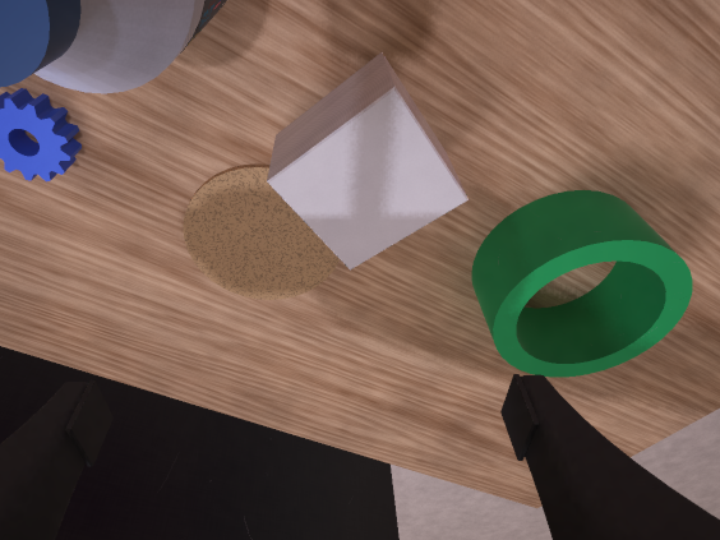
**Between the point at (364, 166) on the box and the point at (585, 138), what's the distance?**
127 mm

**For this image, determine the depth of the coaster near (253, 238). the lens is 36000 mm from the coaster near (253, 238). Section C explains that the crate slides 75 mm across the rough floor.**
That 36000 mm doesn't fit this picture. I'd estimate 266 mm.

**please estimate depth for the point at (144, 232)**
263 mm

